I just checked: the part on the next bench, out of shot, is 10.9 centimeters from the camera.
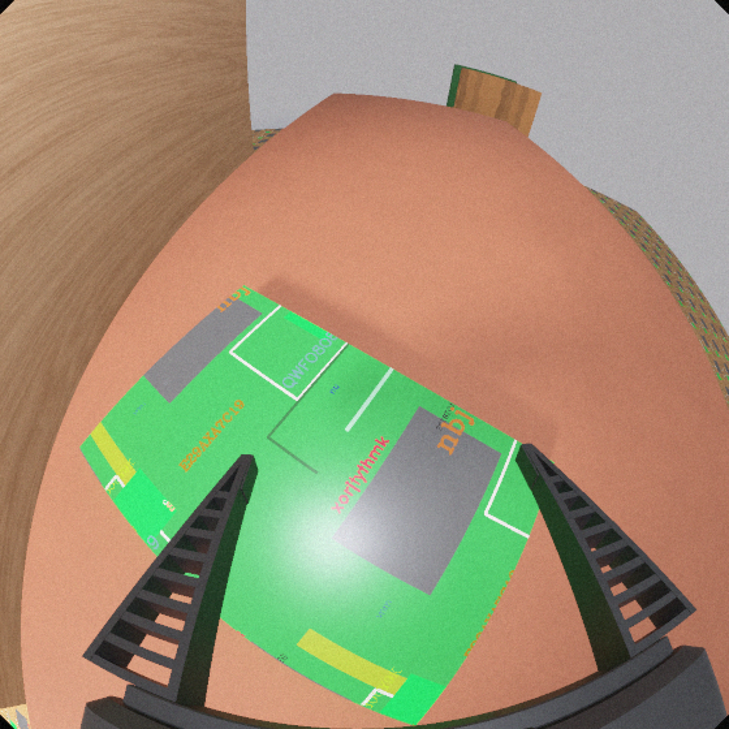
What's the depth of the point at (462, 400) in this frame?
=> 17.8 centimeters
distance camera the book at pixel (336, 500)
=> 13 centimeters
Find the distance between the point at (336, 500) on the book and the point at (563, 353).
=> 19.3 centimeters
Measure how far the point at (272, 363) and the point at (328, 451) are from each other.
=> 5.8 centimeters
